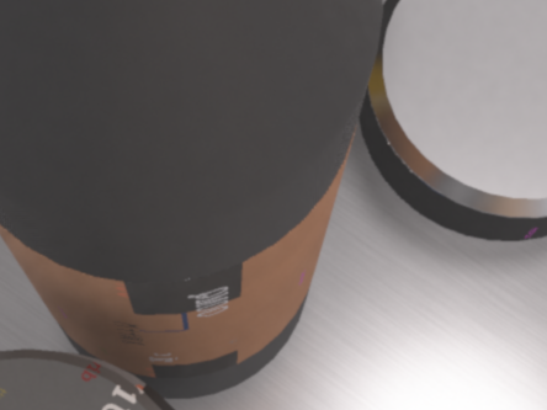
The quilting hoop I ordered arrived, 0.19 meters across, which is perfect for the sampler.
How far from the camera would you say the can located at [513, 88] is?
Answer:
0.363 meters
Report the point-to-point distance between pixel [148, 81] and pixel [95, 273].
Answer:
0.064 meters
